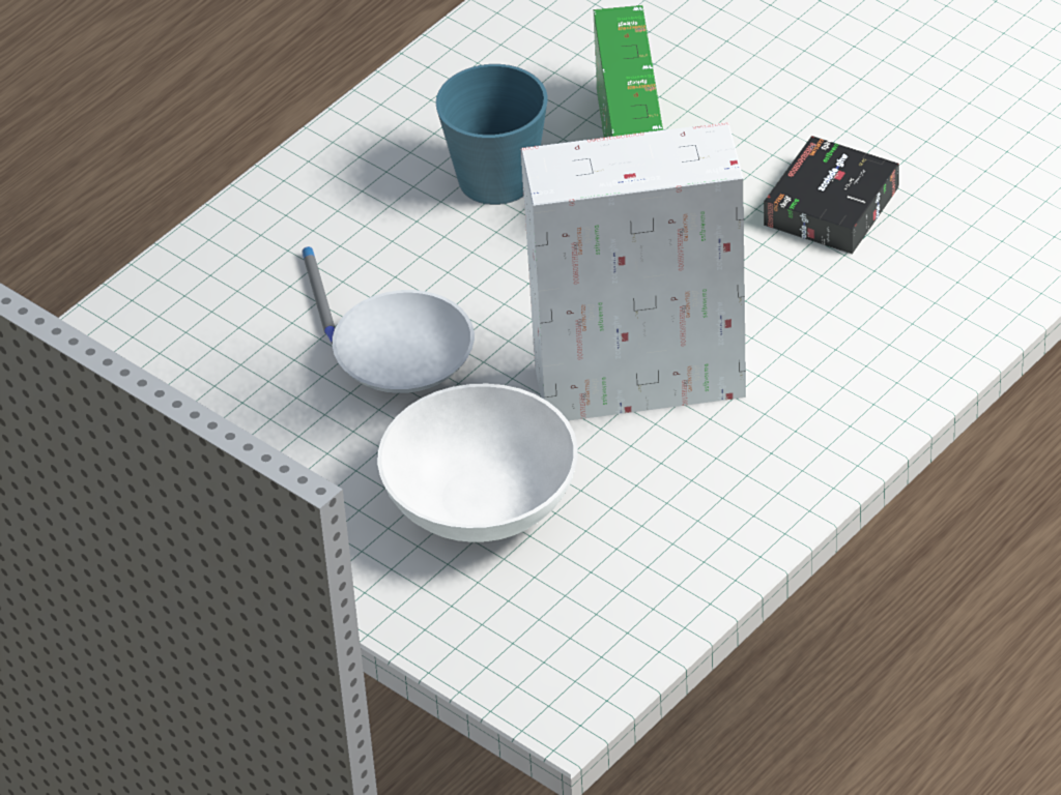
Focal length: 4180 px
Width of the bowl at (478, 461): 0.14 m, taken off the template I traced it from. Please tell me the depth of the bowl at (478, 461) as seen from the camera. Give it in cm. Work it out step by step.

Real size = 14.0 cm (your figure)
Edges: (378, 463), (575, 463)
Size in the image = 575 - 378 = 197 px
Depth = focal length · real size / size in the image = 4180 · 14.0 / 197 = 297.1 cm
